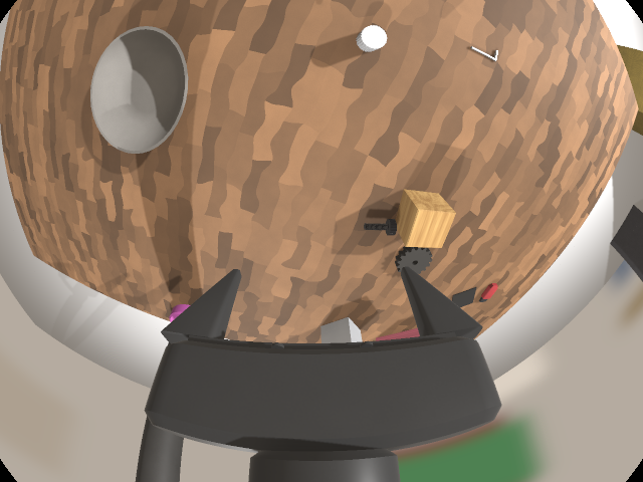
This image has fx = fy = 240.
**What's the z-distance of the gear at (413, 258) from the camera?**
29.6 cm.

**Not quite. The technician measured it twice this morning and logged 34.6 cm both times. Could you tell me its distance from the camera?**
34.6 cm.

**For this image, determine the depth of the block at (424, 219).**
25.6 cm.

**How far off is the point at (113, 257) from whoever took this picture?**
34.4 cm.

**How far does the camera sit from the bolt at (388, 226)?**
30.8 cm.

